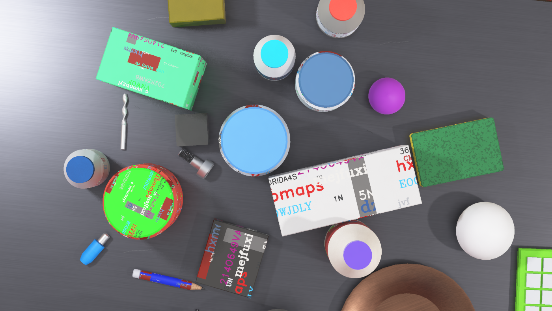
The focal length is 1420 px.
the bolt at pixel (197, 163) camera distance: 165 cm.
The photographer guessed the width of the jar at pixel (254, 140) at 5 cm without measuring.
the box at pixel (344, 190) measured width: 7 cm.
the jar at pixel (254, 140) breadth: 8 cm.
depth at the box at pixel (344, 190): 157 cm.
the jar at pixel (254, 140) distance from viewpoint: 156 cm.
